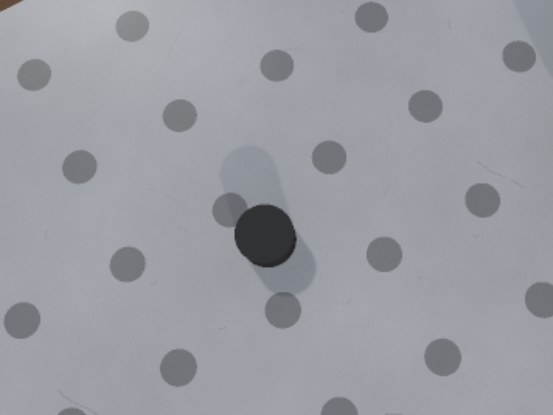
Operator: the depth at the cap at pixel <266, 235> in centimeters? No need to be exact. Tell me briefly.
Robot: Looks like 20 centimetres.
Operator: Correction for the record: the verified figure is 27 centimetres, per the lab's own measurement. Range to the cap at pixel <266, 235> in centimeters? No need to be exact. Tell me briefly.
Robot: 27 centimetres.
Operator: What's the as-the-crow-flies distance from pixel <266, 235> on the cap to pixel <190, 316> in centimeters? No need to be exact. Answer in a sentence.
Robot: It comes to 5 centimetres.
